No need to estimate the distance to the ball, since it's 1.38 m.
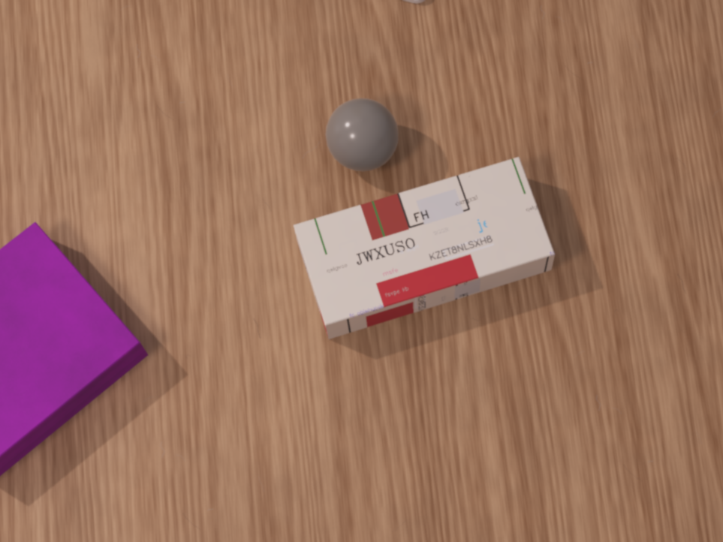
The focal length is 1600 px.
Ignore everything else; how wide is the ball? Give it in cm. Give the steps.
Distance from the camera ≈ 138.0 cm (your figure)
Opposite edges: (326, 134), (398, 134)
Span in the image = 398 - 326 = 72 px
Actual span = distance from the camera * span in the image / focal length = 138.0 * 72 / 1600 = 6.2 cm
